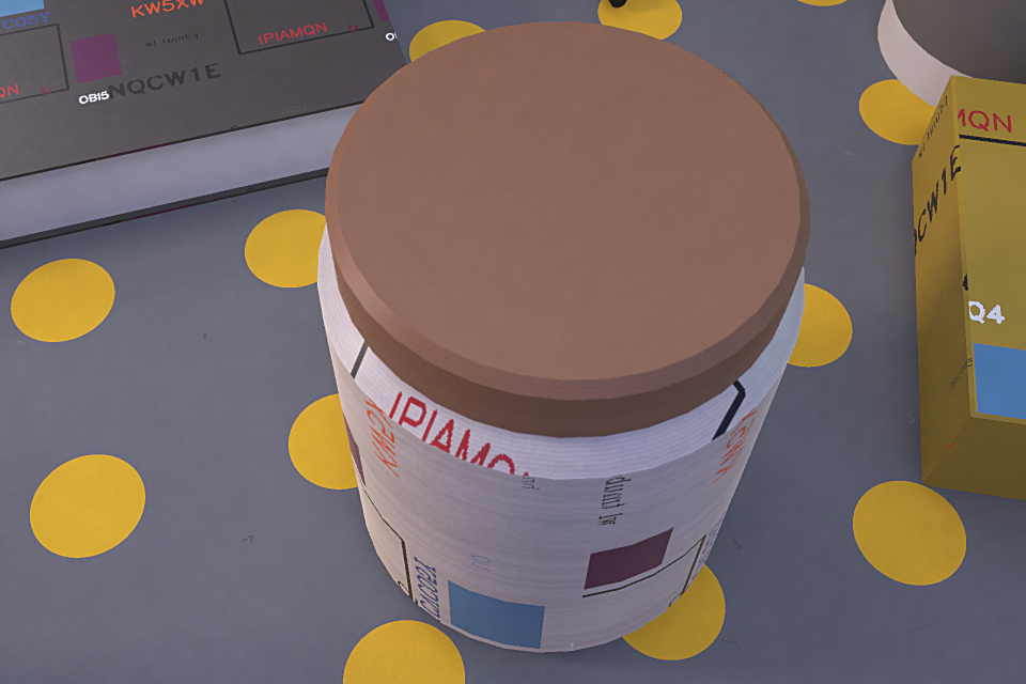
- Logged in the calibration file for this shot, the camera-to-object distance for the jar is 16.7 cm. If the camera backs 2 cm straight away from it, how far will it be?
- 18.7 cm
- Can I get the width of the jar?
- 7.5 cm
